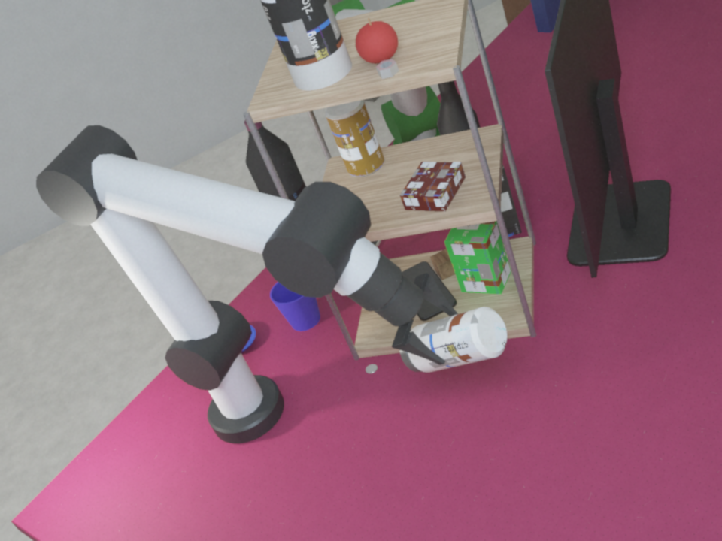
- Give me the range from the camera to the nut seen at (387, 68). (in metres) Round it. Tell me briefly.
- Estimated at 1.3 meters.
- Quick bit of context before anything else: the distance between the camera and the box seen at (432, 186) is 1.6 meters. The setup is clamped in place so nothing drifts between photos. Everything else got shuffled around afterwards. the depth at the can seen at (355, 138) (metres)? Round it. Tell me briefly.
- 1.7 meters.
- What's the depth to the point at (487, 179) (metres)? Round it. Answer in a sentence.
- The depth is 1.5 meters.
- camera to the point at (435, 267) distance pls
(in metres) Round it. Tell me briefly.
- 1.9 meters.
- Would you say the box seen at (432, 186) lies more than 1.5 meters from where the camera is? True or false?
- True
